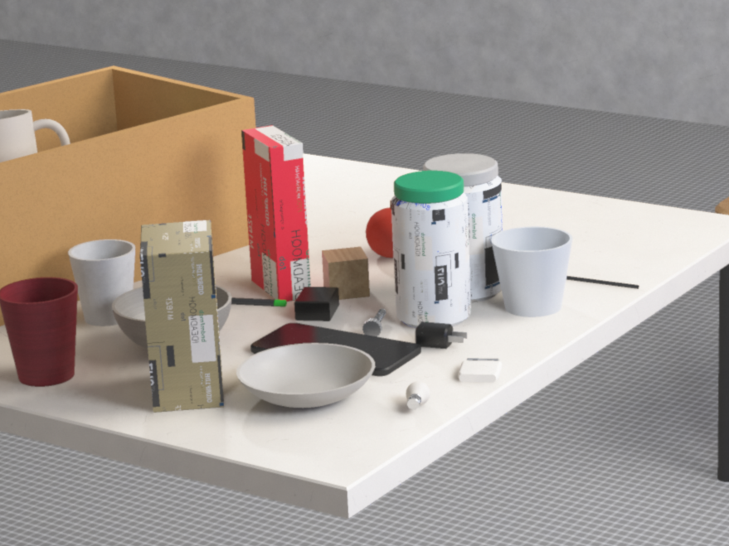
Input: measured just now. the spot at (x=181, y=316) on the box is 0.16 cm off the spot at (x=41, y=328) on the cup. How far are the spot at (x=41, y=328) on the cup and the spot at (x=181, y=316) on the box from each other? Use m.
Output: Roughly 0.16 metres. The 0.16 cm figure must have the wrong number or unit.
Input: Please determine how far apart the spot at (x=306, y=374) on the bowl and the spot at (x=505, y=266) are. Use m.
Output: Approx. 0.26 metres.
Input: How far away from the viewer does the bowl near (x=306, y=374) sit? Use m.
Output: Approx. 2.07 metres.
